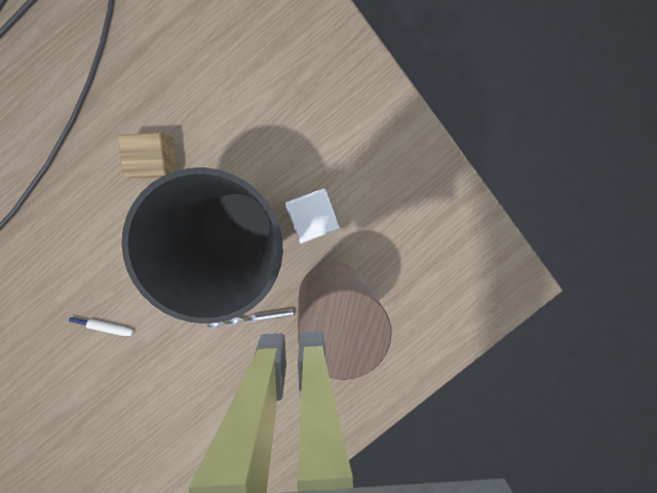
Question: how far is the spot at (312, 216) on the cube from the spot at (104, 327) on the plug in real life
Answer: Roughly 17.9 centimetres in a straight line.

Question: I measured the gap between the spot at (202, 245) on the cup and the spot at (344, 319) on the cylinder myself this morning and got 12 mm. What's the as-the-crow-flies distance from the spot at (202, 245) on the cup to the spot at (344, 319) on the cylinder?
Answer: About 12.1 centimetres, going by the photo. Is 12 mm a typo?

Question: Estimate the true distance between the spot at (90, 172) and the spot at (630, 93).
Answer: About 133.4 centimetres.

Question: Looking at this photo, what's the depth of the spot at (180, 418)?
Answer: Roughly 31.1 centimetres.

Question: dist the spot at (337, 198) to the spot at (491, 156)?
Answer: About 91.8 centimetres.

